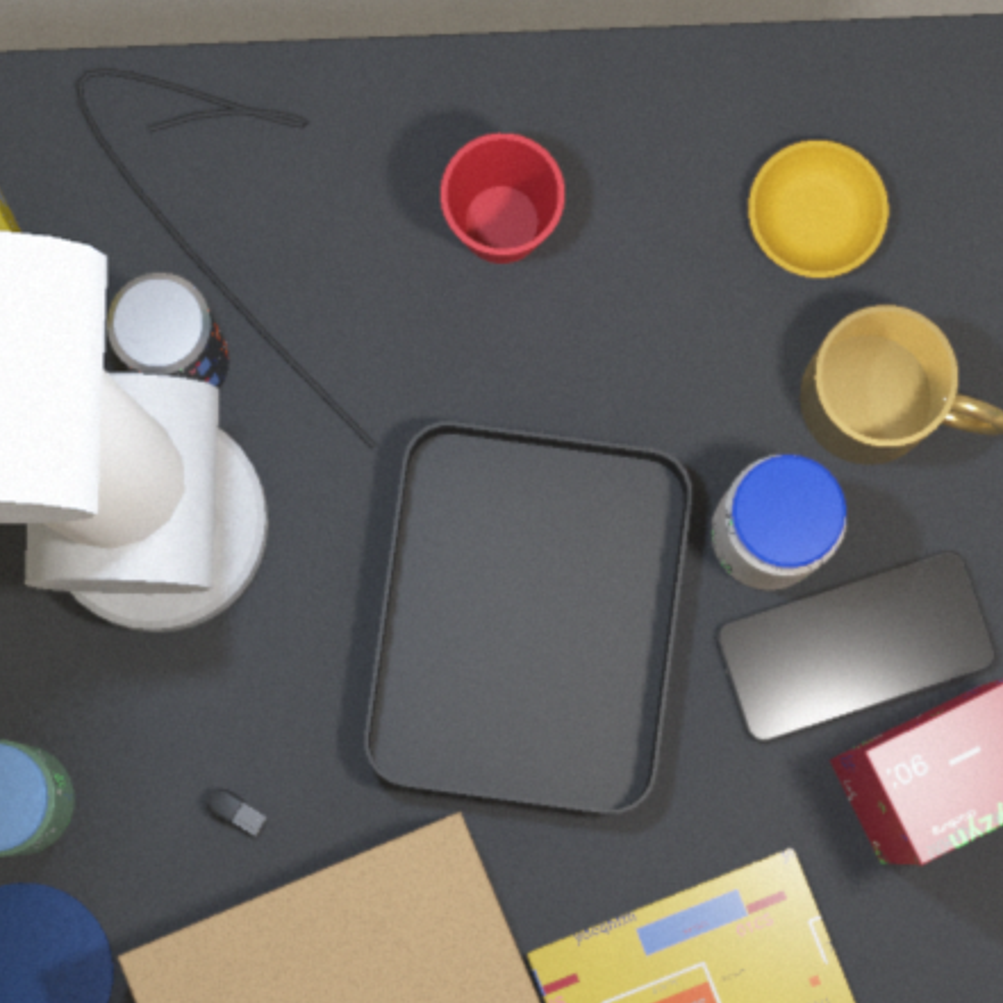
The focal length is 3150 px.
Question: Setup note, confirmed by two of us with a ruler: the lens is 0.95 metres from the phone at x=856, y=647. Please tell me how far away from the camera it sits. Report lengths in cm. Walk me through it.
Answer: Distance from the camera ≈ 95.0 cm (from the question)
No estimate is needed, so the answer is 95.0 cm.
